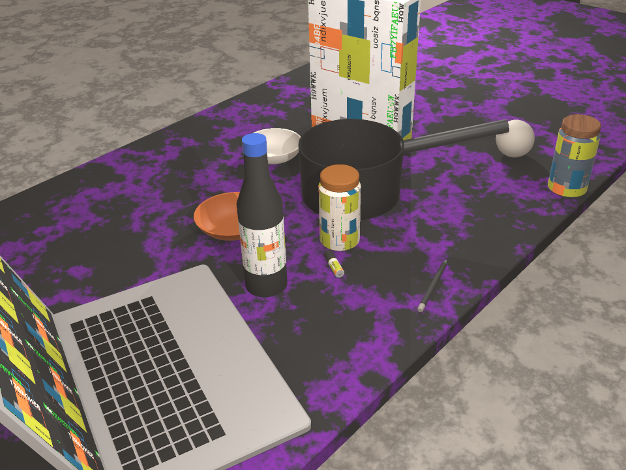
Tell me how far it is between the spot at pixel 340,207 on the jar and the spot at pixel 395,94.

29.9 cm

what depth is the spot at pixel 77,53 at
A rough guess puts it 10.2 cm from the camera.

358.8 cm

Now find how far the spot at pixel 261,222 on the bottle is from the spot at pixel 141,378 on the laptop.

24 cm

